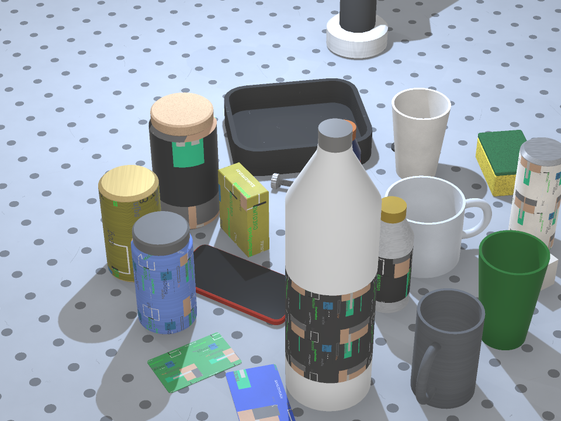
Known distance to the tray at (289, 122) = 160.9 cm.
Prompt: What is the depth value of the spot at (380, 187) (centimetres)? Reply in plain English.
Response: That's 149.9 cm.

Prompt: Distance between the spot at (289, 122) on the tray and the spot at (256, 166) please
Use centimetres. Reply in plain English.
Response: It comes to 12.5 cm.

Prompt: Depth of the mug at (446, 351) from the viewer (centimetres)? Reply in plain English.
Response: That's 115.7 cm.

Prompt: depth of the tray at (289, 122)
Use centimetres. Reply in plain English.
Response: 160.9 cm from the camera.

